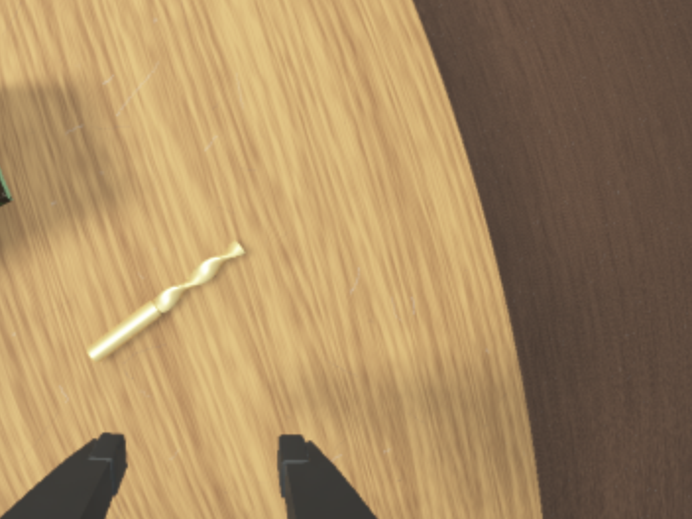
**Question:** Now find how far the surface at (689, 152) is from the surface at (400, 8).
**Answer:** 158.8 centimetres

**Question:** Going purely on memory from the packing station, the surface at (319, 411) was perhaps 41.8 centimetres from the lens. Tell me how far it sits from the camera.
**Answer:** 23.4 centimetres

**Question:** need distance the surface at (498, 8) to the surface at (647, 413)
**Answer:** 112.2 centimetres

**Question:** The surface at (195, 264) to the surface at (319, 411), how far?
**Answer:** 8.1 centimetres

